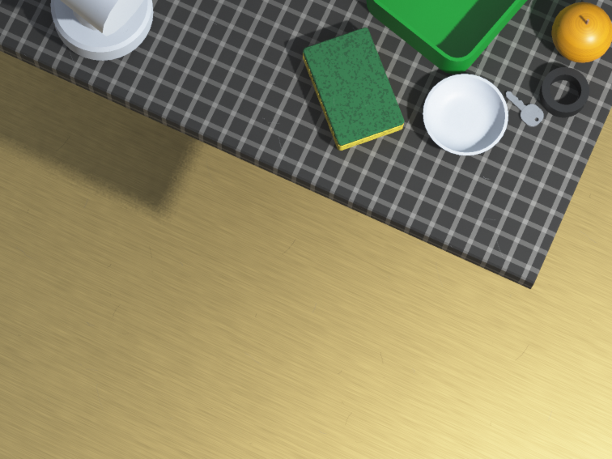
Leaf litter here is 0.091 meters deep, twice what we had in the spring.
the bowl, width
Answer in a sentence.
In reality, the bowl is 0.08 meters wide.
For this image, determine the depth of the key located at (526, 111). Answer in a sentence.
Seen from the camera, the key located at (526, 111) lies at a depth of 2.09 meters.
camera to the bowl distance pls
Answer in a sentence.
The depth of the bowl is 2.09 meters.
